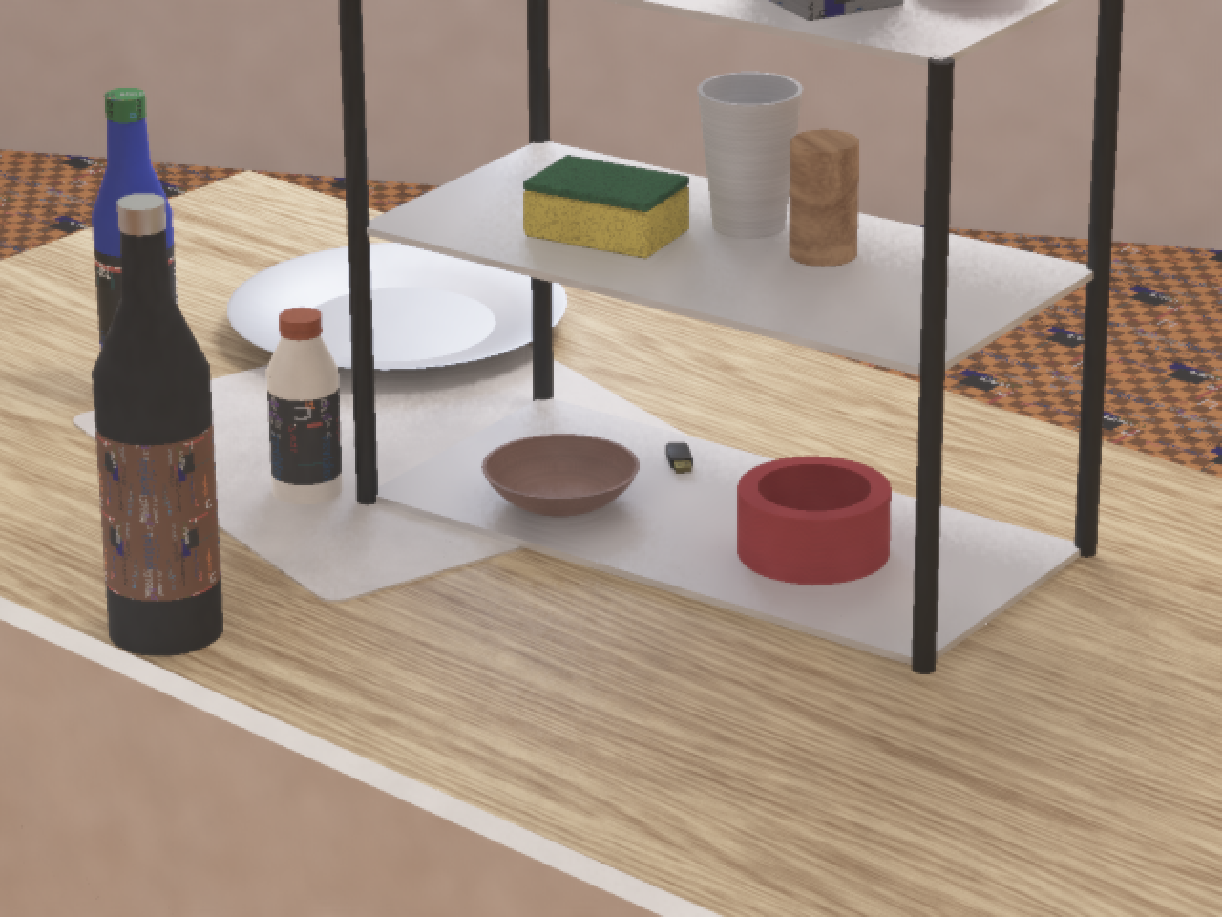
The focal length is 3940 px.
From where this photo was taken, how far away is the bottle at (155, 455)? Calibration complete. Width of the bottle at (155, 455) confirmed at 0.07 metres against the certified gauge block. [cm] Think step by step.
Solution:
True size = 7.0 cm (your figure)
Opposite edges: (97, 428), (213, 421)
Apparent size = √((213 − 97)² + (428 − 421)²) = 116 px
Depth = focal length × true size ÷ apparent size = 3940 × 7.0 ÷ 116 = 237.8 cm
